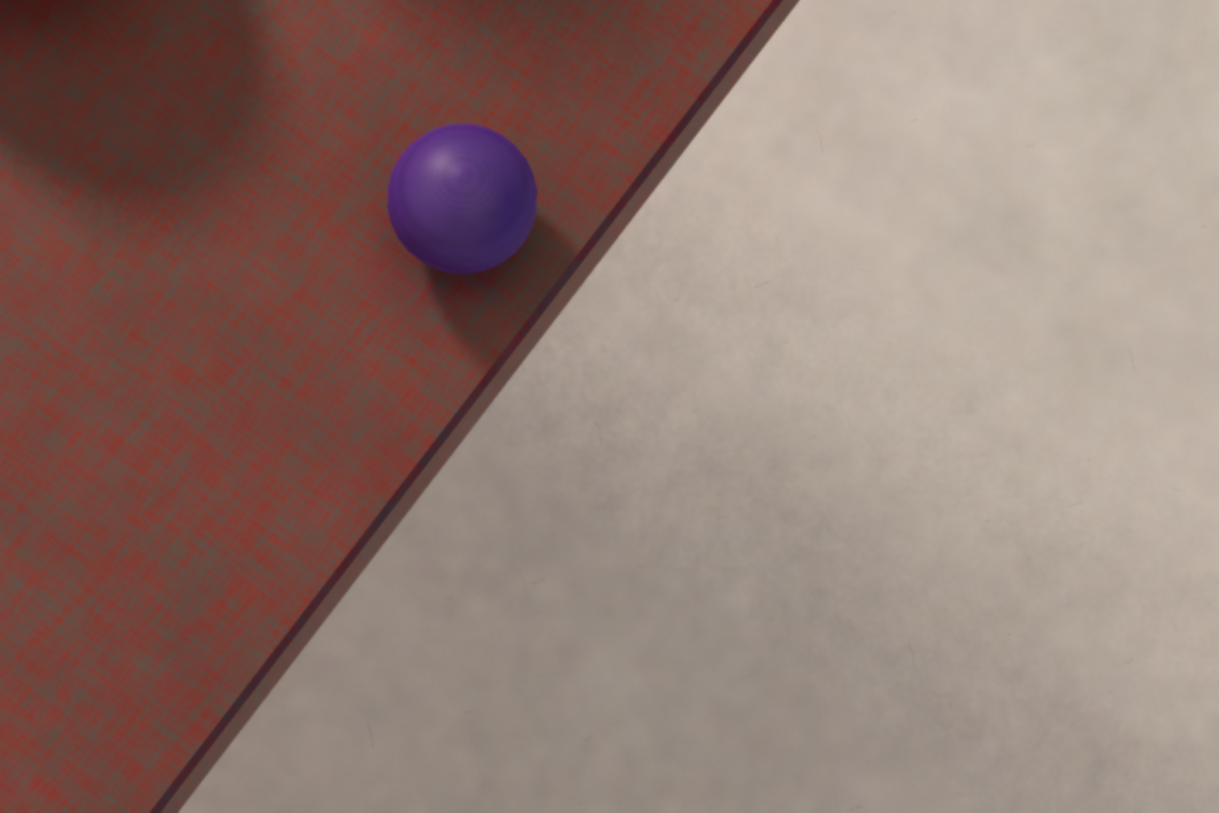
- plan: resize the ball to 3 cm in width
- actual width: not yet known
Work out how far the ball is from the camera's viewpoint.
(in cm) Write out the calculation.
True span ≈ 3.9 cm
Opposite edges: (388, 198), (536, 198)
Span in pixels = 536 − 388 = 148 px
Focal length ≈ 5140 px
Distance from the camera = focal length × true span / span in pixels = 5140 × 3.9 / 148 = 135.4 cm
